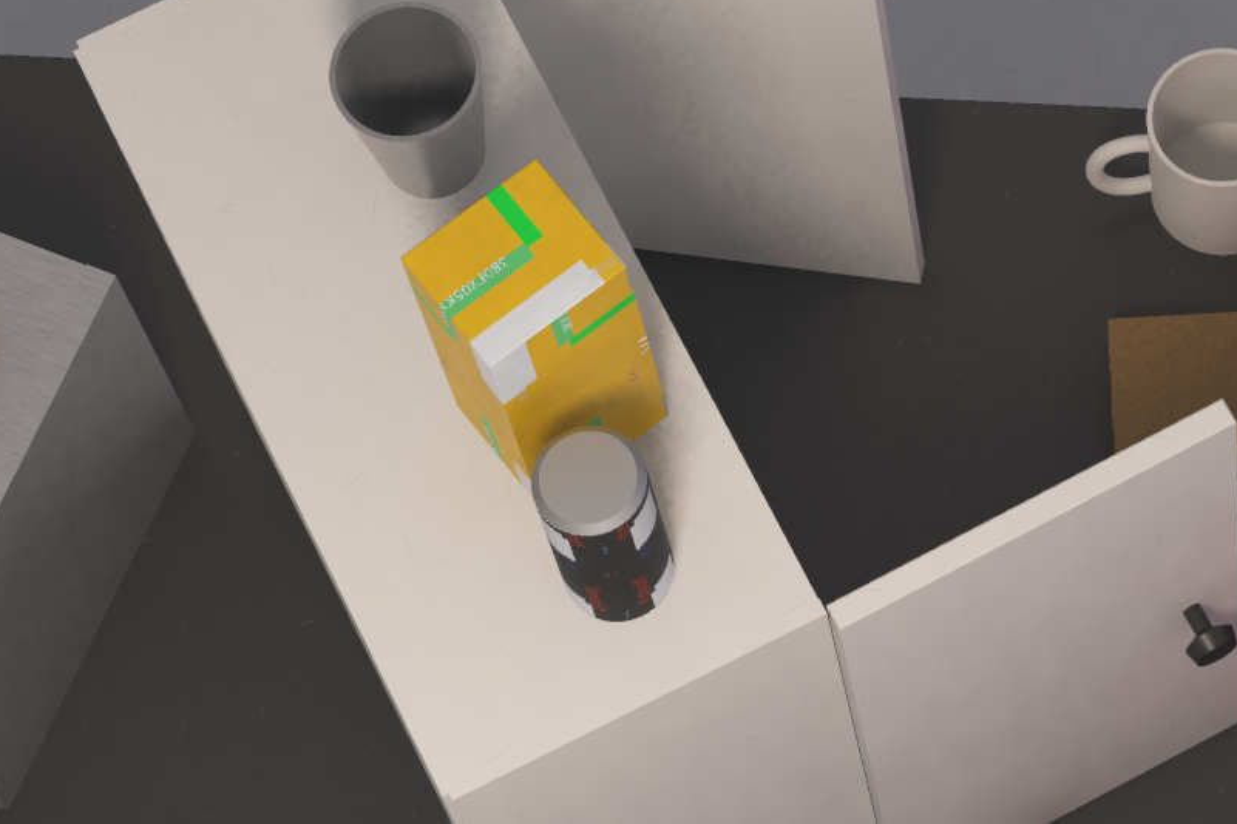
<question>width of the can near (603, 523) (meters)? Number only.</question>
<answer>0.05</answer>
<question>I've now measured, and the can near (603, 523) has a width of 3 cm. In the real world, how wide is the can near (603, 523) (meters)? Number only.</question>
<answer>0.03</answer>
